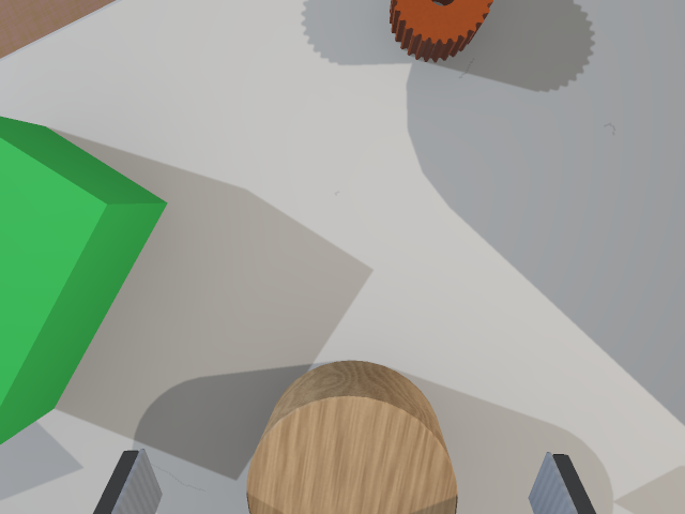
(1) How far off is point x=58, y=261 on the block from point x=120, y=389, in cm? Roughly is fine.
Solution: Straight line: 6 cm.
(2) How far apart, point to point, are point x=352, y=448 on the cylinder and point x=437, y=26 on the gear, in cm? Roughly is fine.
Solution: About 11 cm, straight-line.
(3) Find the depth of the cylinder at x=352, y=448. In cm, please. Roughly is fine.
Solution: Estimated at 11 cm.
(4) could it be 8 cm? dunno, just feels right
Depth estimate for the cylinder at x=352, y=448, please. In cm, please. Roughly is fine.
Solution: Roughly 11 cm from the viewpoint.
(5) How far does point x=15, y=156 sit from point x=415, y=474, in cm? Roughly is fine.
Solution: 13 cm or so.
